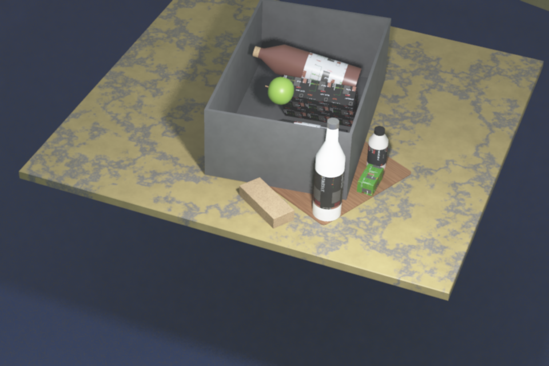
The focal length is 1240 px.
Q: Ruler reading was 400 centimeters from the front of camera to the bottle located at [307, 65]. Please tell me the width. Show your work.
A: Depth = 400.0 cm (as stated)
Edges: (302, 78), (310, 52)
Size in the image = √((310 − 302)² + (78 − 52)²) = 27 px
Actual size = depth × size in the image ÷ focal length = 400.0 × 27 ÷ 1240 = 8.7 cm
